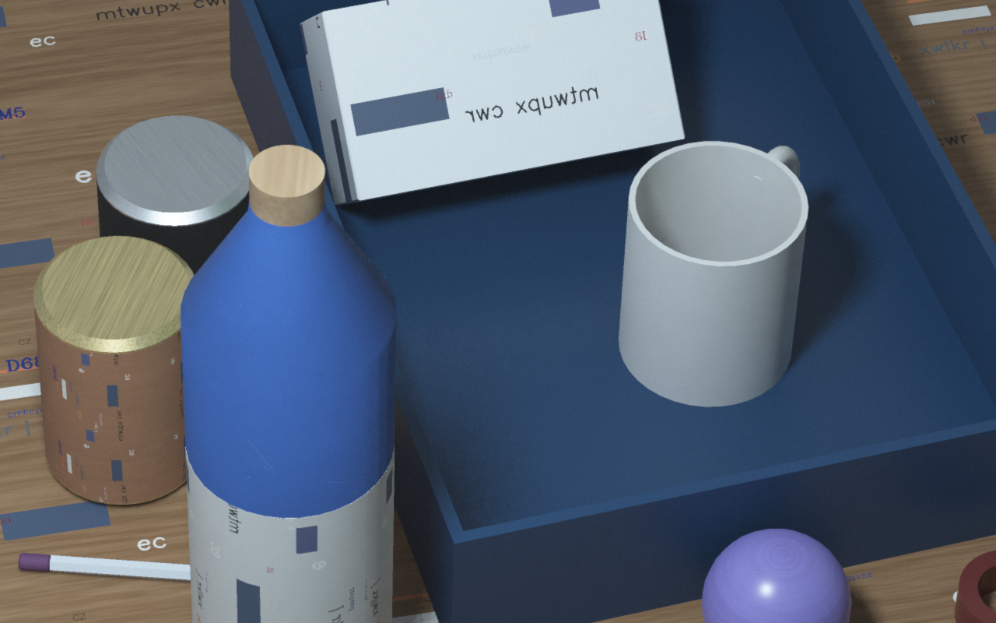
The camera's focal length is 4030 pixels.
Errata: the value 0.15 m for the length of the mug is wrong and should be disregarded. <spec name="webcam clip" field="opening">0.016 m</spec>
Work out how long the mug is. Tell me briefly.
around 0.13 m

